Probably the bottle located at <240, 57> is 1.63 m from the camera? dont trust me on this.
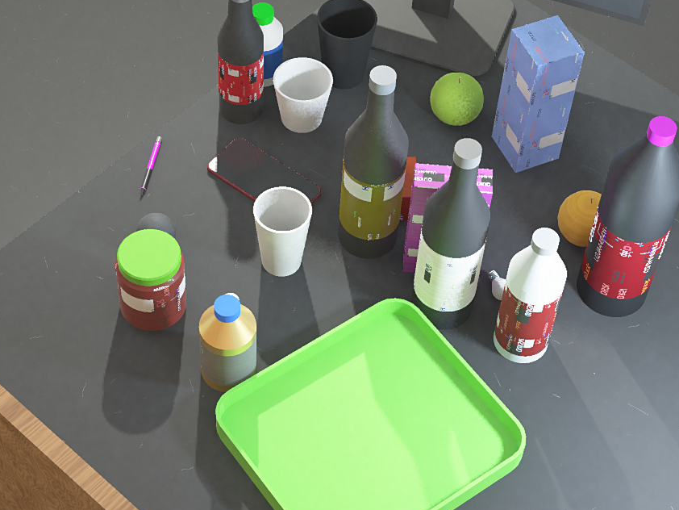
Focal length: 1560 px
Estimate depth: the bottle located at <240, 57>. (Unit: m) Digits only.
1.99

